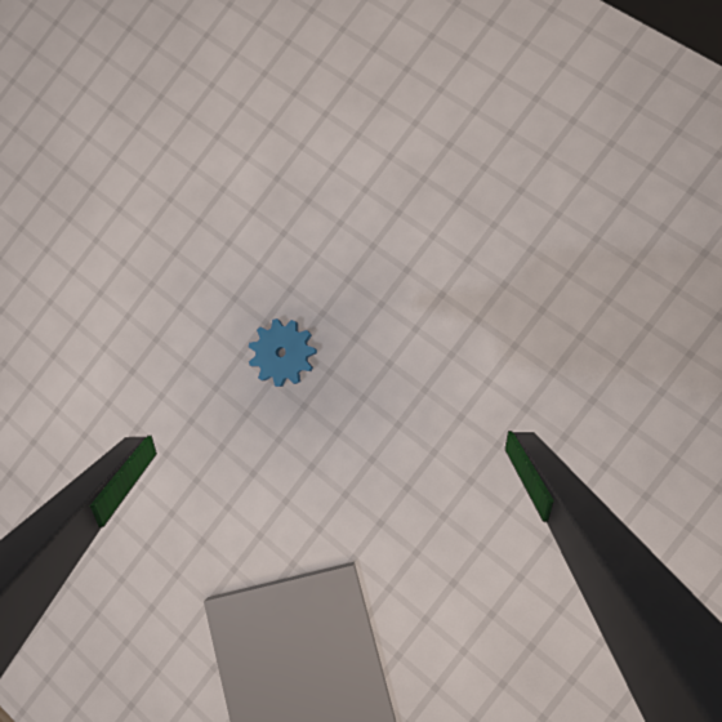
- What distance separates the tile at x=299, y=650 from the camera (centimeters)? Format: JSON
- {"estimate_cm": 25.9}
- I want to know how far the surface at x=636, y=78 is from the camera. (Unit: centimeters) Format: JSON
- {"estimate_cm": 26.9}
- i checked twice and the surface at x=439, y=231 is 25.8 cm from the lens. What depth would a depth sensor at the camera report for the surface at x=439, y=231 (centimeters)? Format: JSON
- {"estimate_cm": 25.8}
